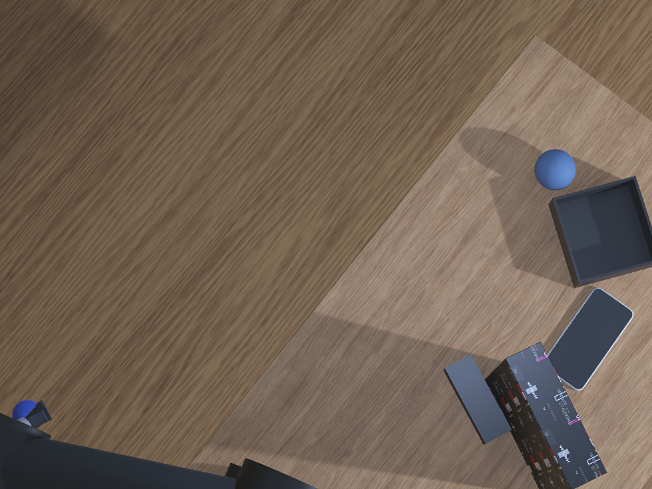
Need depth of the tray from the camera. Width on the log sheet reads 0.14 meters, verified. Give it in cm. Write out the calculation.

Actual span ≈ 14.0 cm (your figure)
Edges: (561, 245), (649, 218)
Span in the image = √((649 − 561)² + (245 − 218)²) = 92 px
Focal length ≈ 1470 px
Distance = focal length × actual span ÷ span in the image = 1470 × 14.0 ÷ 92 = 223.7 cm
